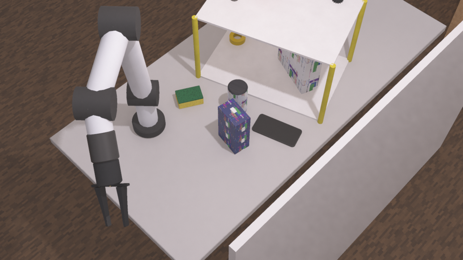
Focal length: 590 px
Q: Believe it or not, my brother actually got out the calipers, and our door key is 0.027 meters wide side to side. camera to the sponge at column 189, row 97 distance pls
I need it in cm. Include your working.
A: Real size ≈ 8.8 cm
Opposite edges: (176, 99), (202, 94)
Apparent size = √((202 - 176)² + (99 - 94)²) = 26 px
Distance = focal length × real size / apparent size = 590 × 8.8 / 26 = 199.7 cm
